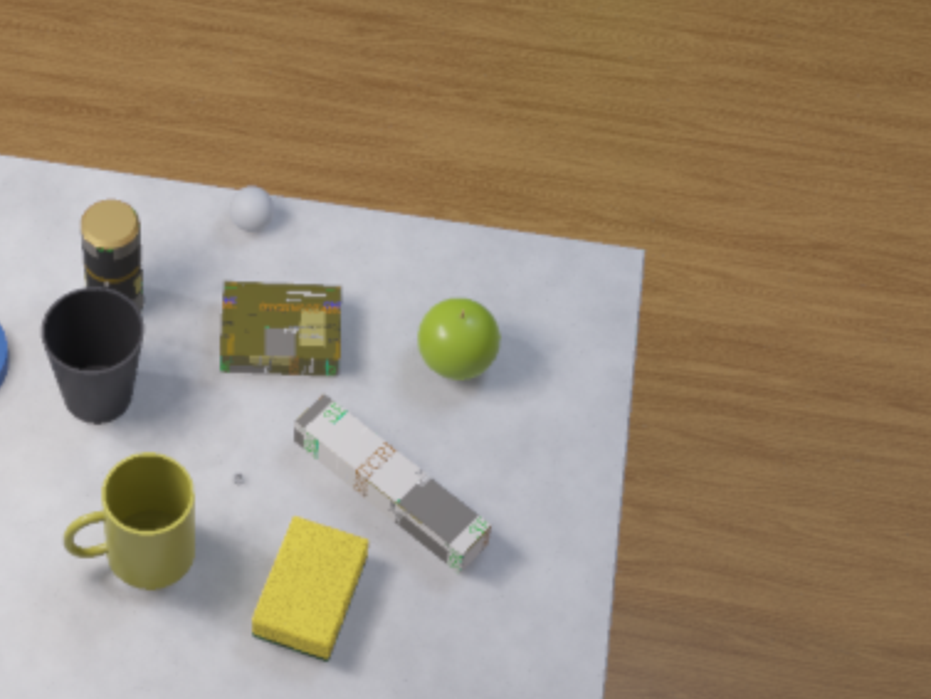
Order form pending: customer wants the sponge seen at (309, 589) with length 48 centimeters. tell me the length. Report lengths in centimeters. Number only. 11
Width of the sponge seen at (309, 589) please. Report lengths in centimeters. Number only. 7
